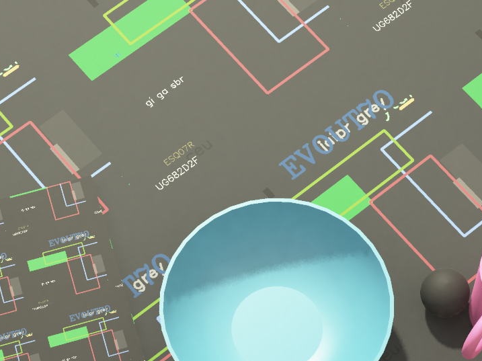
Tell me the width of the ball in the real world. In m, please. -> roughly 0.04 m
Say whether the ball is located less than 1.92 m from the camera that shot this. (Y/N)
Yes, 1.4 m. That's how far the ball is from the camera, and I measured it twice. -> Y
